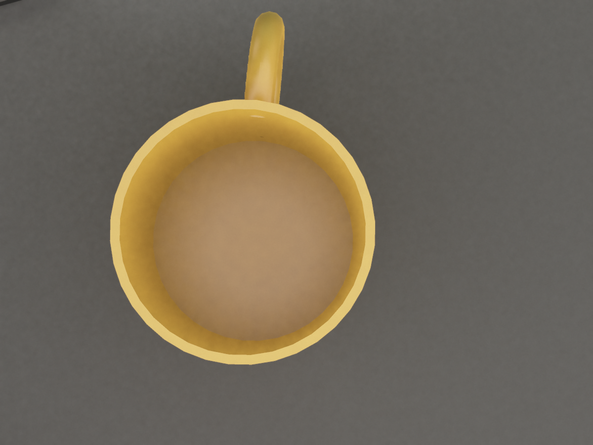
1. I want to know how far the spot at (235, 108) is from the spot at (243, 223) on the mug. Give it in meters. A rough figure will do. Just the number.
0.1
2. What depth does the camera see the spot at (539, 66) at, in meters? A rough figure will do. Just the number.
0.5
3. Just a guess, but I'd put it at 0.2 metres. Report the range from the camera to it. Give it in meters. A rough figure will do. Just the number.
0.5
